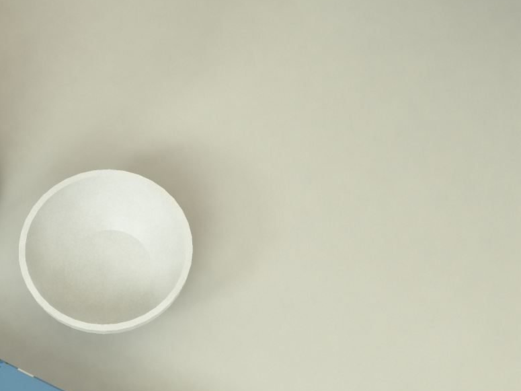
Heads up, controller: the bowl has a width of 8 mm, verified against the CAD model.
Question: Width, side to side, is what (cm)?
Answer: Roughly 8 cm. The 8 mm figure must have the wrong number or unit.

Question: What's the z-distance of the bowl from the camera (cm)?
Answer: That's 79.1 cm.

